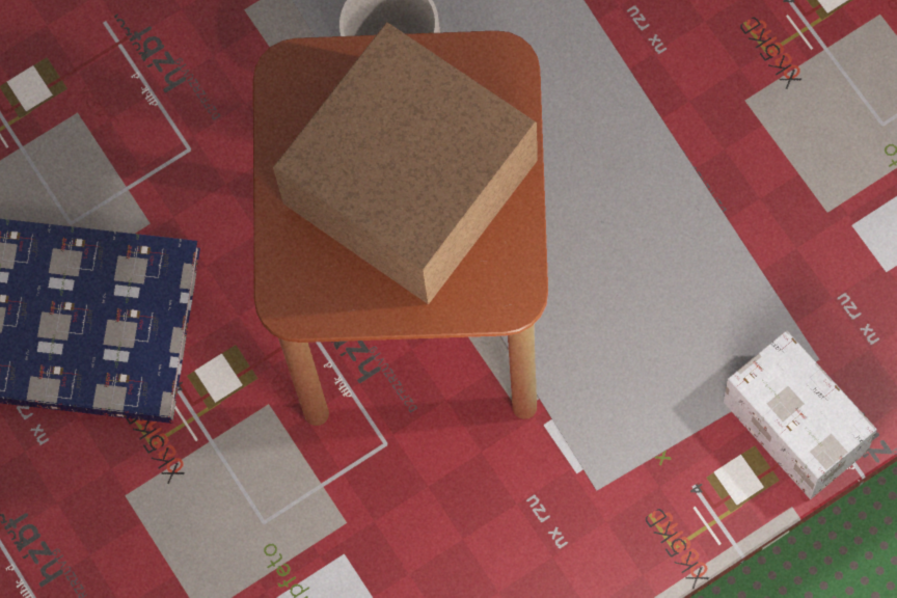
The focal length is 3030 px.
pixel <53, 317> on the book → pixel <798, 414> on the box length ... 2.1 feet
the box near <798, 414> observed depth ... 8 feet
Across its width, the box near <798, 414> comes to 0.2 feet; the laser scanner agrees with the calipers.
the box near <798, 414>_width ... 0.2 feet
